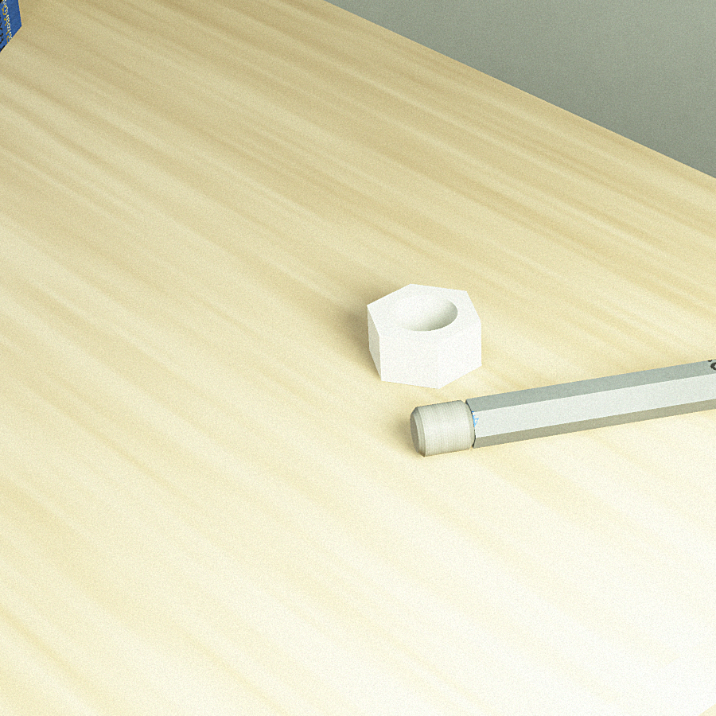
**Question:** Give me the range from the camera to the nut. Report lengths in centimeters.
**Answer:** 39.5 cm.

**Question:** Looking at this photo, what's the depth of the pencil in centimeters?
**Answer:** 38.4 cm.

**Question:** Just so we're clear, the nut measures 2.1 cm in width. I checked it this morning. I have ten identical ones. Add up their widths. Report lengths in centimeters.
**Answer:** 21 cm.

